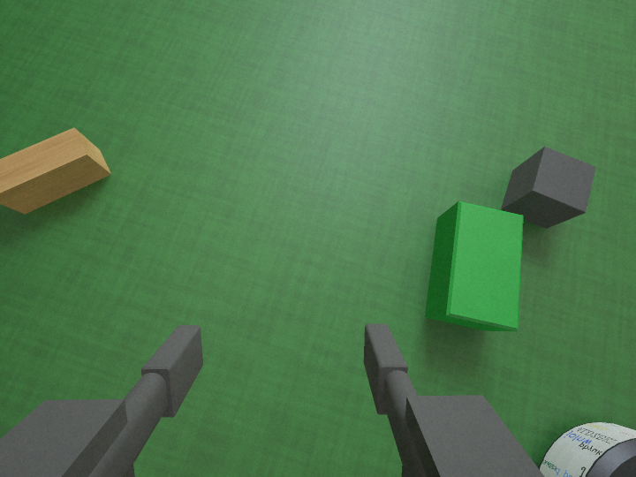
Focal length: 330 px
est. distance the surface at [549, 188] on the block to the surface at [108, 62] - 29.5 cm.
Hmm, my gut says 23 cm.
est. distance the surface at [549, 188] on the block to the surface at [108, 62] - 29.5 cm.
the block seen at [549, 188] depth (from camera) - 18.6 cm.
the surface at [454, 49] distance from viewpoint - 24.7 cm.
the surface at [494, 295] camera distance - 16.7 cm.
